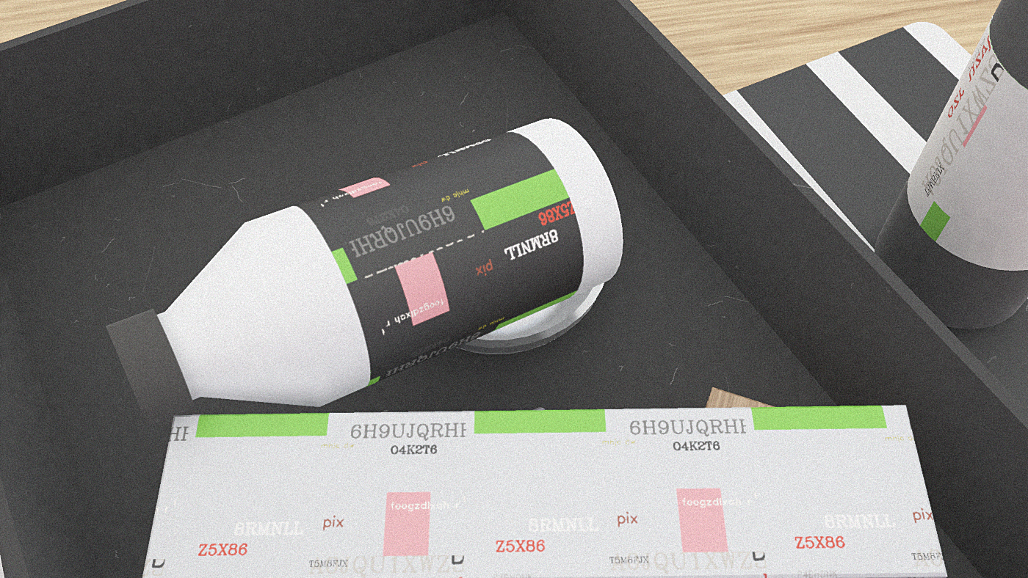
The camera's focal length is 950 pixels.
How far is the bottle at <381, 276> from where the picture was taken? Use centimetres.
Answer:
26.2 cm
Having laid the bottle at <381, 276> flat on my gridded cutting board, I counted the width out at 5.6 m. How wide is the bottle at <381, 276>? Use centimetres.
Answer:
5.6 m can't be right. It looks like about 5.6 cm.
